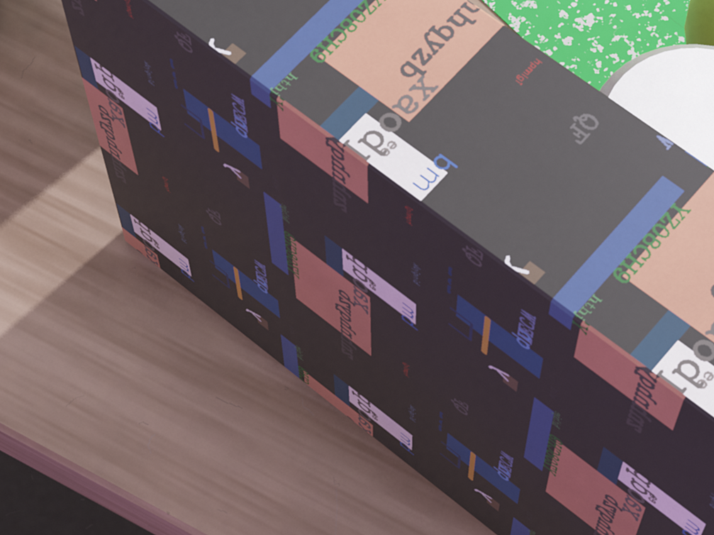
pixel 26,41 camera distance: 736 millimeters
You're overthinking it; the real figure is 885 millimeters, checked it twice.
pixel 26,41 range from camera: 885 millimeters
